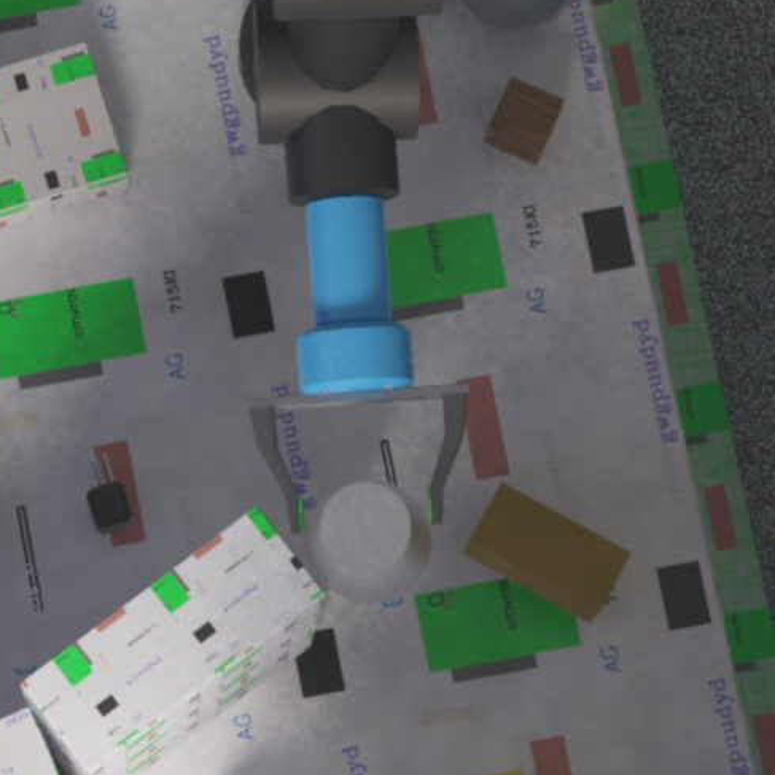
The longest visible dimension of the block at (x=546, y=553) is 0.09 meters.
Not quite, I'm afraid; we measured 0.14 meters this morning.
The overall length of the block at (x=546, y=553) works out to 0.14 meters.
